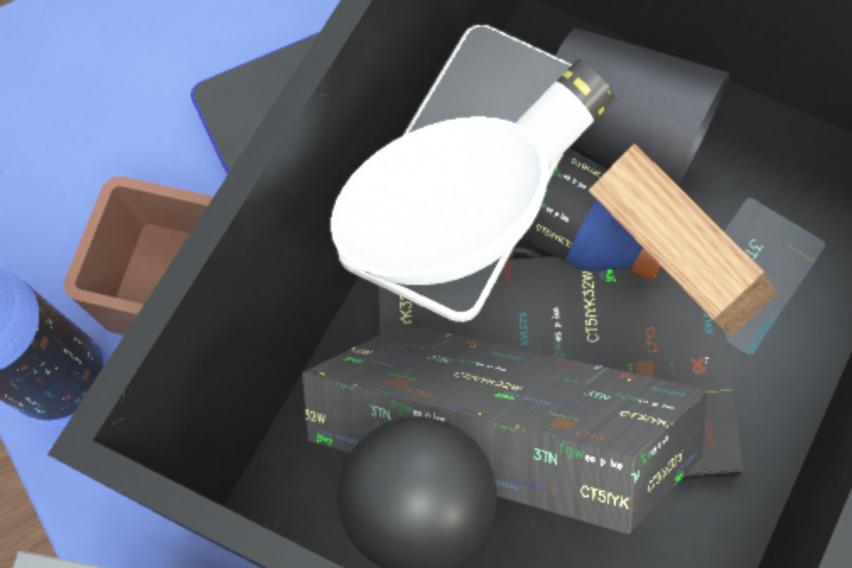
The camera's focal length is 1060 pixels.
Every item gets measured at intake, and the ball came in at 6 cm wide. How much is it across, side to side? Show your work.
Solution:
Real size = 6.0 cm (as stated)
No estimate is needed, so the answer is 6.0 cm.
